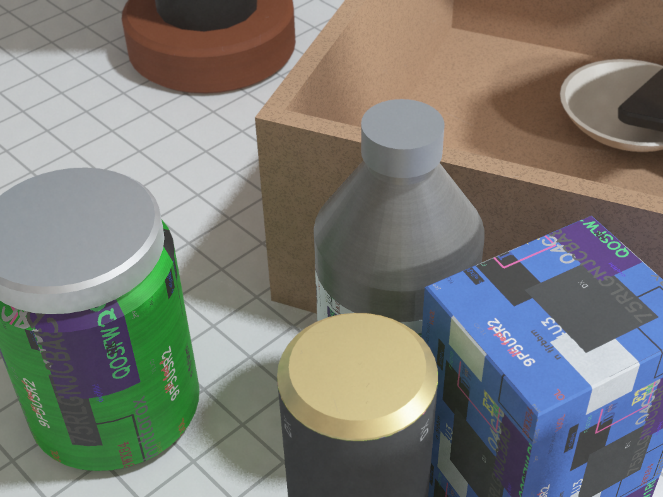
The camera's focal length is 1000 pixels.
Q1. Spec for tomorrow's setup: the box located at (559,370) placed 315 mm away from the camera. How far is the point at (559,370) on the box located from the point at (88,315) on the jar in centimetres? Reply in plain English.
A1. About 18 cm.

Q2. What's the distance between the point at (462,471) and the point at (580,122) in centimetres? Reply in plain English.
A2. Estimated: 28.9 cm.

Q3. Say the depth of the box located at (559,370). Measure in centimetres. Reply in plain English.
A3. Approximately 32.5 cm.

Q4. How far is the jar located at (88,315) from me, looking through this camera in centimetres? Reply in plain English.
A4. 38.7 cm or so.

